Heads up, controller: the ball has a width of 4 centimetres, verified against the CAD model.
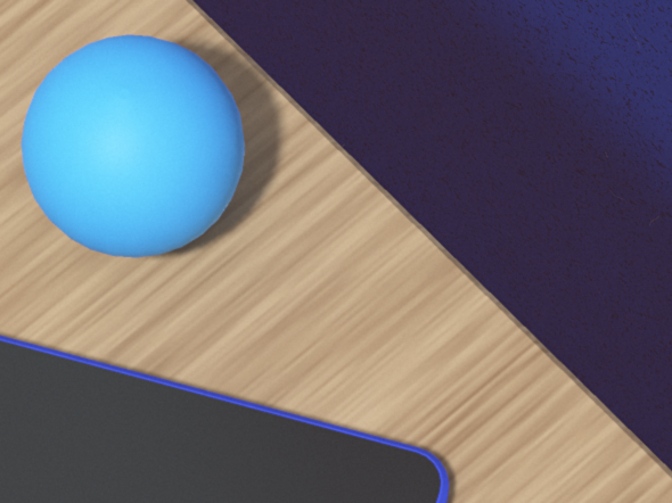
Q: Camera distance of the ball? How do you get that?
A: Actual size ≈ 4.0 cm (as stated)
Edges: (22, 160), (241, 131)
Size in the image = √((241 - 22)² + (160 - 131)²) = 221 px
Focal length ≈ 3230 px
Depth = focal length · actual size / size in the image = 3230 · 4.0 / 221 = 58.5 cm
